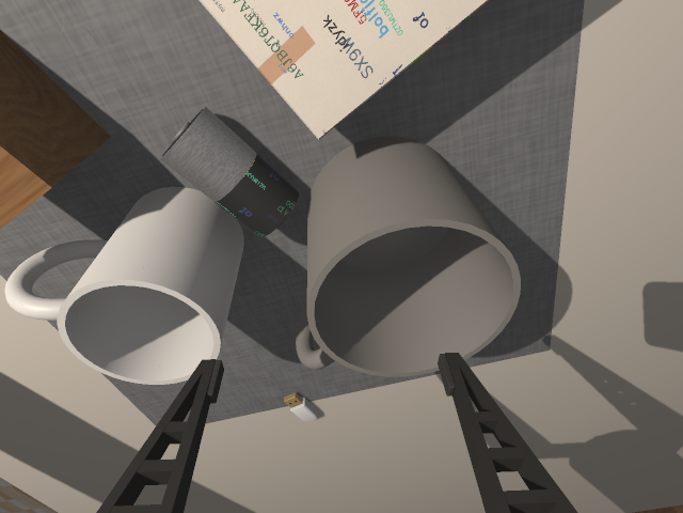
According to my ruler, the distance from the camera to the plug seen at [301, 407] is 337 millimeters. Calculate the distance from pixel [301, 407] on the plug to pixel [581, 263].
I get 245 millimeters.
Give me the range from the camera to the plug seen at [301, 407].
337 millimeters, going by the figure you gave.
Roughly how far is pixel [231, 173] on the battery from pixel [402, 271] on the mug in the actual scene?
125 millimeters
